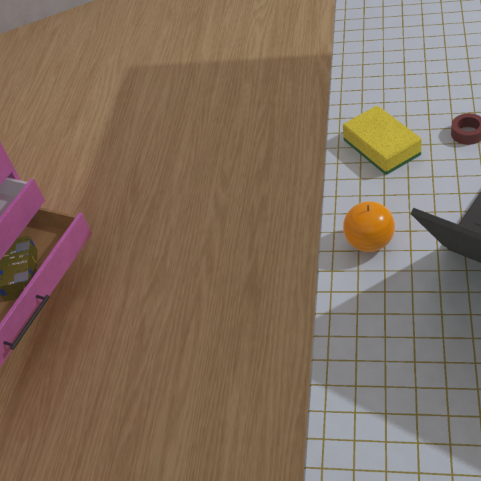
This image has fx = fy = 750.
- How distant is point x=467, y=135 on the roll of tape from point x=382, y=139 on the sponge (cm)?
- 12.6 cm.
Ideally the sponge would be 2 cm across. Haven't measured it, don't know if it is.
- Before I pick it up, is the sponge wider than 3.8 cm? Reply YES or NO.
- YES.
